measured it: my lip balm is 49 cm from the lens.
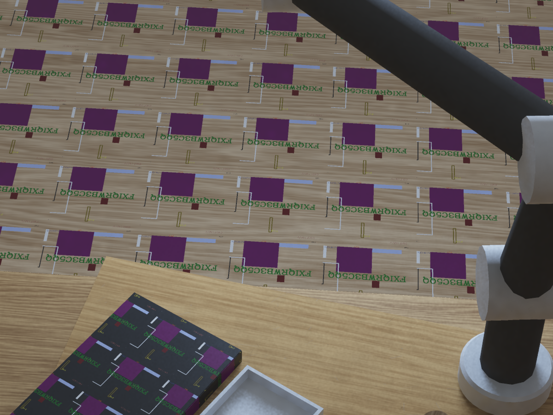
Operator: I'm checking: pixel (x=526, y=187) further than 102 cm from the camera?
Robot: Yep
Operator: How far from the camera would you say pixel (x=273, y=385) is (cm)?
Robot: About 195 cm
